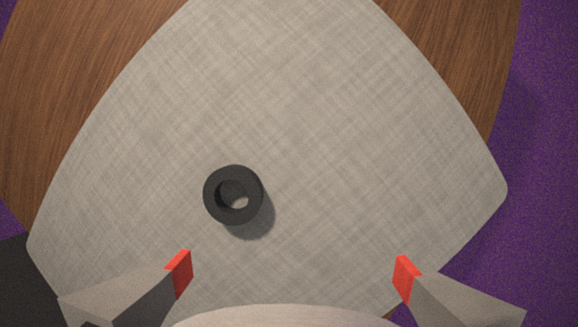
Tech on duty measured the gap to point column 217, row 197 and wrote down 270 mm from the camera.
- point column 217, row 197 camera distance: 270 mm
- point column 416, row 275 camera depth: 106 mm
